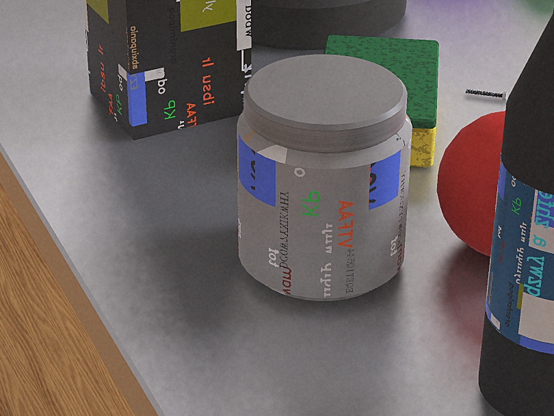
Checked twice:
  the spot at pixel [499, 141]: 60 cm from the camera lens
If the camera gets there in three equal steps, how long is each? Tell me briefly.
Going by the figure you gave, it's 20 cm.

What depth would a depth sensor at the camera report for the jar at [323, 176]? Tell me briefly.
56.5 cm.

